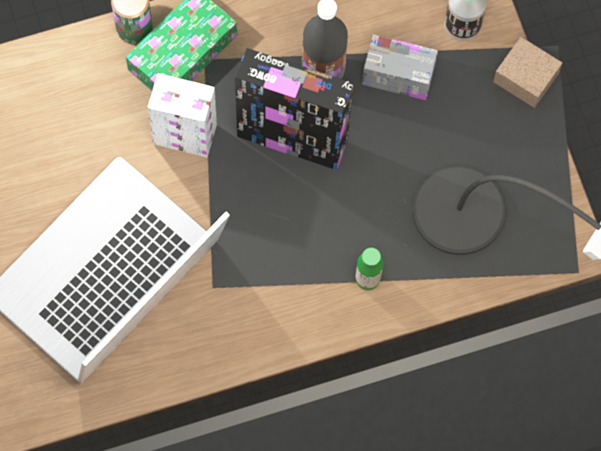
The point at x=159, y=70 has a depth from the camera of 3.7 m.
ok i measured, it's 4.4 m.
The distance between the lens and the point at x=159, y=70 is 4.4 m.
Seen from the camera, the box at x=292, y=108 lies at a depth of 4.2 m.
